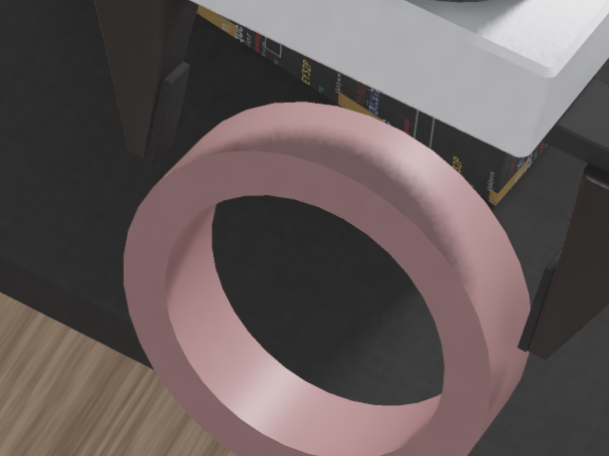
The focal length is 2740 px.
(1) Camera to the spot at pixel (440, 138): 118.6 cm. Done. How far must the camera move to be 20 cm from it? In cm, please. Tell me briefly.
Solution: That would be 98.6 cm.
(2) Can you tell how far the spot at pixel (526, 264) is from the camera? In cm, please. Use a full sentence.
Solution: The spot at pixel (526, 264) has a depth from the camera of 118.3 cm.
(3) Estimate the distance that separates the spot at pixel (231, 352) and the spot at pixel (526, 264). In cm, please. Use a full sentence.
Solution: The direct distance between the spot at pixel (231, 352) and the spot at pixel (526, 264) works out to 31.9 cm.
